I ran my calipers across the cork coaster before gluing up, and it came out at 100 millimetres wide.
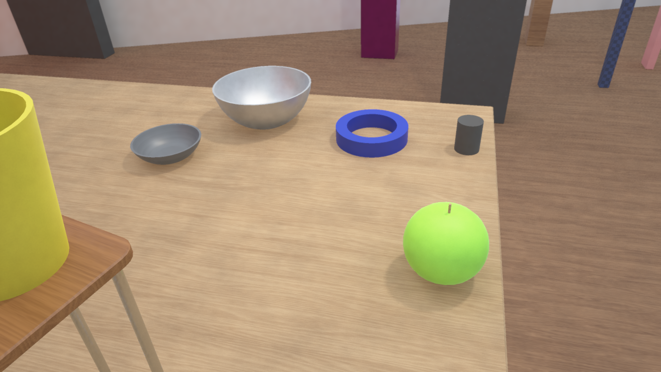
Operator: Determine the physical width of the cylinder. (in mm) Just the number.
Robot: 35
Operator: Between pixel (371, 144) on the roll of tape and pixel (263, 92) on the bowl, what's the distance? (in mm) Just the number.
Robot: 263
